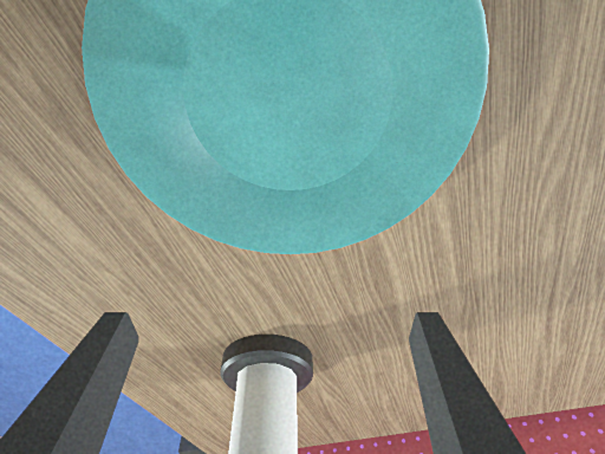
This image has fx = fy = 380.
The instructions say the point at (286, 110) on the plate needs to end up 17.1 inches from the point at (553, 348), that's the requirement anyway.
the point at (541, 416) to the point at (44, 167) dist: 24.1 inches
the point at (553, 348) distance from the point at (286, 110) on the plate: 14.2 inches
